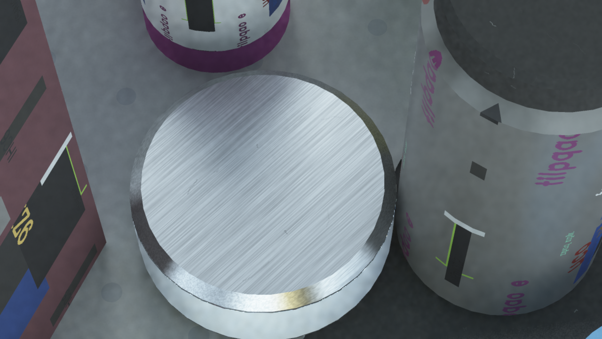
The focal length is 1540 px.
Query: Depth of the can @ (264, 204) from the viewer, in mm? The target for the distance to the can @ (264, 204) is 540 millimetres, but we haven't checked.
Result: 484 millimetres.
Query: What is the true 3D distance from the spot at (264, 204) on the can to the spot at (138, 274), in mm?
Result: 56 millimetres.
